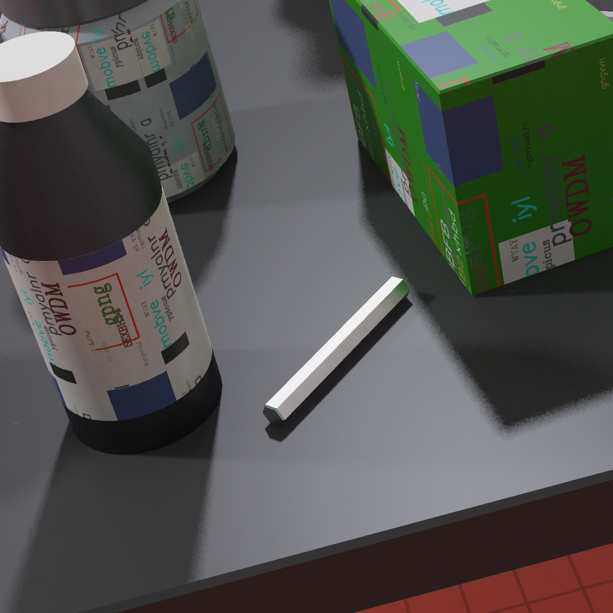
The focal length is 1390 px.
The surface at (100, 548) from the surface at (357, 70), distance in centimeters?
22.1 cm
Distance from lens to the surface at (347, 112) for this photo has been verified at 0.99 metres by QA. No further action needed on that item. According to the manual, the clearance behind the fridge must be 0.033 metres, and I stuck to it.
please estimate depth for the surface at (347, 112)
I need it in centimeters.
99 cm
